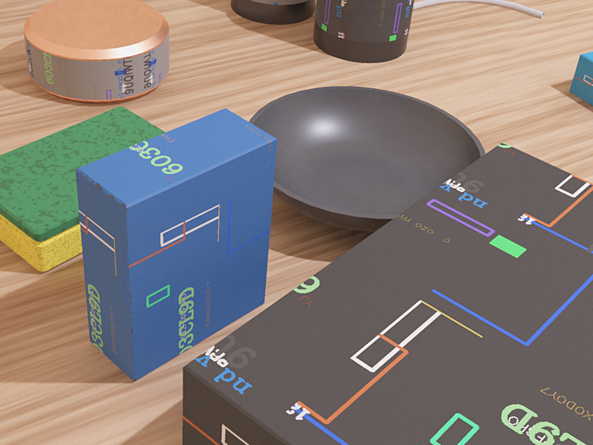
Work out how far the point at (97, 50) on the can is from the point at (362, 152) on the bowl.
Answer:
160 mm or so.
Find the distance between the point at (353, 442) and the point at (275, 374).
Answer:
Estimated: 36 mm.
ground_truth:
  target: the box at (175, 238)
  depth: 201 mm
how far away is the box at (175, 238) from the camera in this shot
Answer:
The depth is 201 mm.
